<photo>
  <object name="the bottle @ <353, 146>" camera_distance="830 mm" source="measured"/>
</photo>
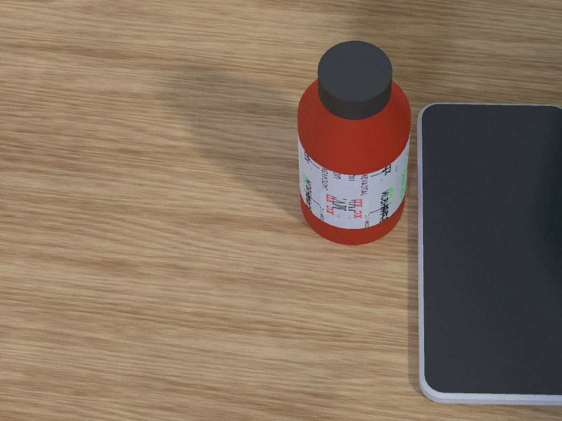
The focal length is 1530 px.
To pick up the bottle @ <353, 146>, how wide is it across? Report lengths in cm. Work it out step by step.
Depth = 83.0 cm (from the question)
Edge pixels: (298, 143), (408, 143)
Size in the image = 408 - 298 = 110 px
Real size = depth · size in the image / focal length = 83.0 · 110 / 1530 = 6.0 cm
